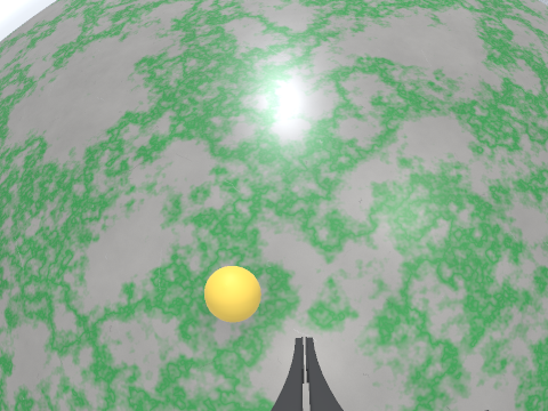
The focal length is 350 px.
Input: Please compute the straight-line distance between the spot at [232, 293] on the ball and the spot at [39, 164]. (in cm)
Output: 31.3 centimetres.
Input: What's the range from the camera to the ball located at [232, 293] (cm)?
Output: 21.6 centimetres.
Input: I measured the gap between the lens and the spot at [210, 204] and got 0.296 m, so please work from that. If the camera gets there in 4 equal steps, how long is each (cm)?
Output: 7.4 centimetres.
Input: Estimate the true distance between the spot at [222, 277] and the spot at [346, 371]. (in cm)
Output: 10.8 centimetres.
